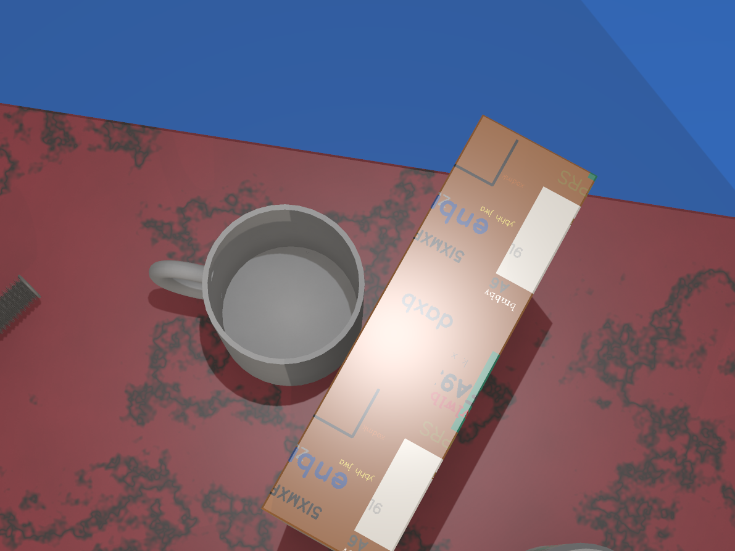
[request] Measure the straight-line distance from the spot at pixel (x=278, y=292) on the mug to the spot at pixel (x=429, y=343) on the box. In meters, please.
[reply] 0.303
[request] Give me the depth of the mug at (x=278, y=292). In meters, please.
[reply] 0.969
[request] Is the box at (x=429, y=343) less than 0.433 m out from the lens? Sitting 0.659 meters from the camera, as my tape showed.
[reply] no
